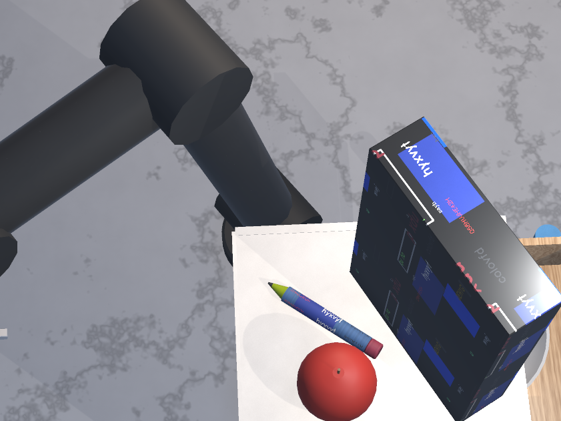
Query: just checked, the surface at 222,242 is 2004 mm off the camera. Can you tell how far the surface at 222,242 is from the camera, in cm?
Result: 200.4 centimeters
